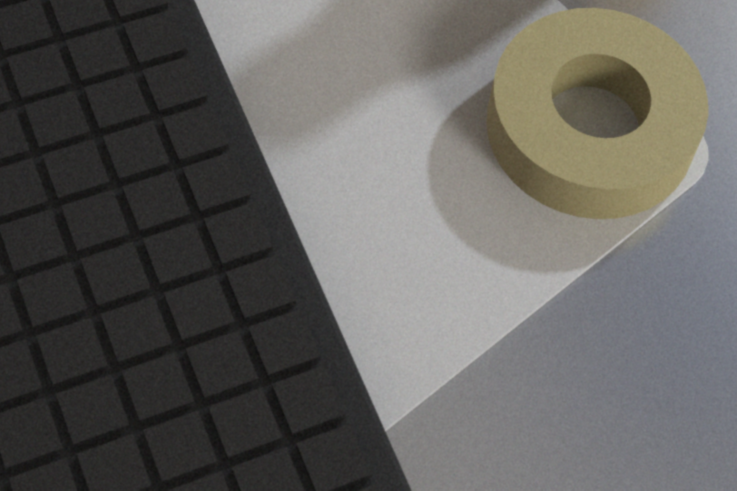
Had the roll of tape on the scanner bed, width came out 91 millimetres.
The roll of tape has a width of 91 millimetres.
